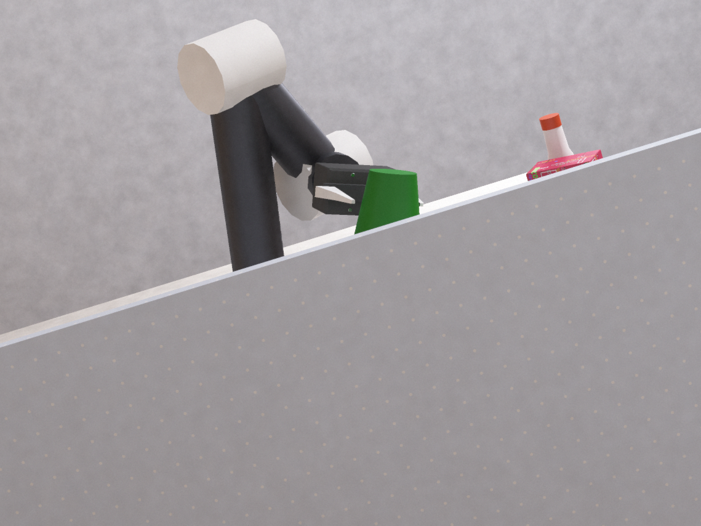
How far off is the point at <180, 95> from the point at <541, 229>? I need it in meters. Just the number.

3.49

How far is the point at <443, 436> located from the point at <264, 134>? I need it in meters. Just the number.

0.48

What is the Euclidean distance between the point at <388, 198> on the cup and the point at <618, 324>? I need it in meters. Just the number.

0.3

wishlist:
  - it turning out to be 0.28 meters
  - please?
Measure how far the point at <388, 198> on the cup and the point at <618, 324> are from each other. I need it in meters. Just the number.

0.3

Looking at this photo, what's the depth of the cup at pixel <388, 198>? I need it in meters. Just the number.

1.81

